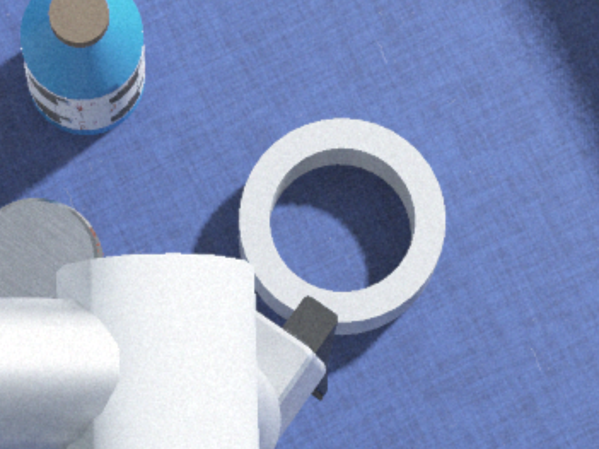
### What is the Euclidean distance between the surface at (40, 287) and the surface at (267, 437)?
0.33 m

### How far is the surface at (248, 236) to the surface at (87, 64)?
0.14 m

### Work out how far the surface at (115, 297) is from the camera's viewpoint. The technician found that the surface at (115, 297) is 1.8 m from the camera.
1.8 m

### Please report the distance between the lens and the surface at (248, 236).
2.36 m

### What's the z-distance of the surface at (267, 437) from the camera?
1.94 m

